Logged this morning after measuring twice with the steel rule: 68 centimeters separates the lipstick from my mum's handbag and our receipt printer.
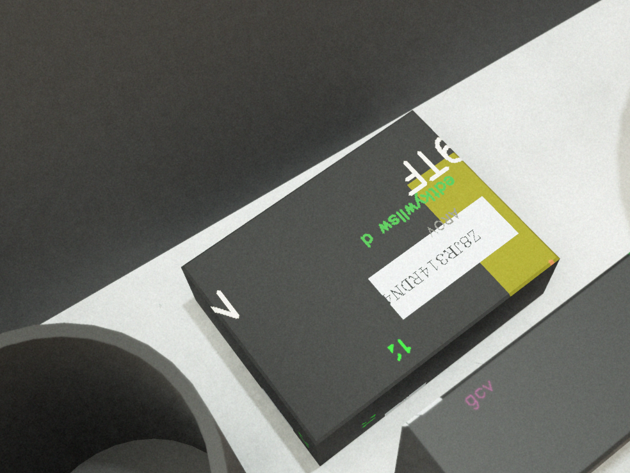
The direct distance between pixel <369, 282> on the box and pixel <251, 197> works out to 6 centimeters.
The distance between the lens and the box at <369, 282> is 25 centimeters.
